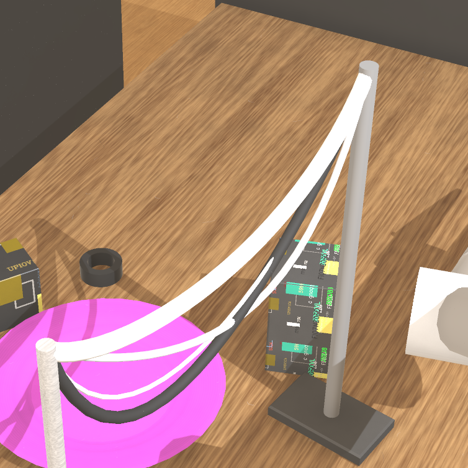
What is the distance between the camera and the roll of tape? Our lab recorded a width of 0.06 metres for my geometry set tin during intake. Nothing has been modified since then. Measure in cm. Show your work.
True size: about 4.9 cm
Endpoints: (80, 268), (122, 266)
Size in pixels = sqrt((122 - 80)^2 + (268 - 266)^2) = 42 px
Focal length: about 1210 px
Depth = focal length * true size / size in pixels = 1210 * 4.9 / 42 = 141.2 cm
